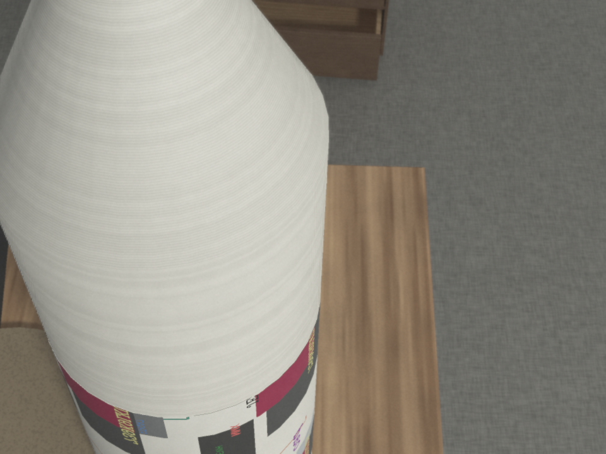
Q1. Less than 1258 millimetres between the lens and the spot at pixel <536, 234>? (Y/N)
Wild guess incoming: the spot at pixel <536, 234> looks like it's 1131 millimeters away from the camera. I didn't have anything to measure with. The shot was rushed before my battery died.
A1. N.

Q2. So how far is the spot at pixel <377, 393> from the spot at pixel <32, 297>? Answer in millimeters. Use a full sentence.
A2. The direct distance between the spot at pixel <377, 393> and the spot at pixel <32, 297> works out to 231 millimetres.

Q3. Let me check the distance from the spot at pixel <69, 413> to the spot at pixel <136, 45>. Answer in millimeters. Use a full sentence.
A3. The straight-line distance between the spot at pixel <69, 413> and the spot at pixel <136, 45> is 287 millimetres.

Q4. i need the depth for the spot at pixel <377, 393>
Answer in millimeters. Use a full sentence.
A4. The depth of the spot at pixel <377, 393> is 451 millimetres.

